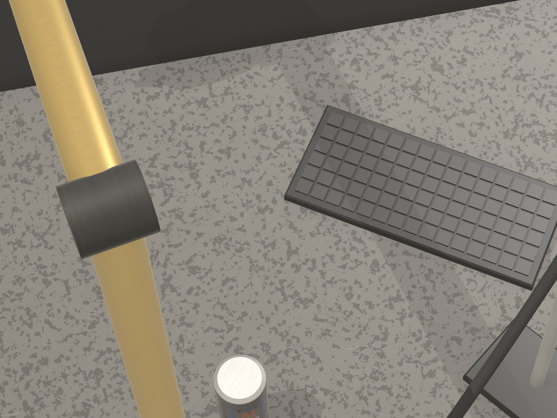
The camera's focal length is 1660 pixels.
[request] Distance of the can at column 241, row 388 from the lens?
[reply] 1.67 m
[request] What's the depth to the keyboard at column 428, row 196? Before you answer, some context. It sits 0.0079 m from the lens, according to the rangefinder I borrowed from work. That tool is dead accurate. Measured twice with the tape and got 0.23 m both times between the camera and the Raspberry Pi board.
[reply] It looks closer to 1.89 m, so I'd double-check that 0.0079 m.
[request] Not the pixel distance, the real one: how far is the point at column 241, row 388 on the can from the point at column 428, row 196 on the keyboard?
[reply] 0.36 m
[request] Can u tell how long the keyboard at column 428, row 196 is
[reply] 0.3 m
